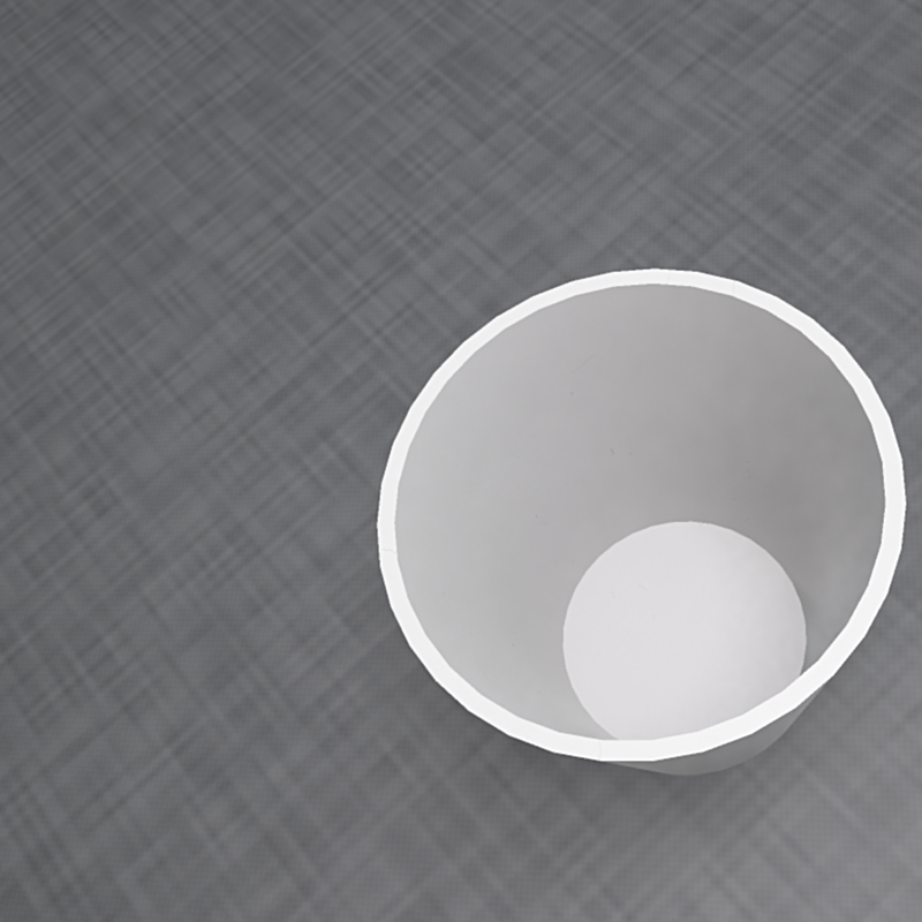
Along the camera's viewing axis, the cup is 28 cm out.
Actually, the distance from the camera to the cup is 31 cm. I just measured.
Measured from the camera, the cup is 31 cm away.
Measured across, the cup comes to 10 cm.
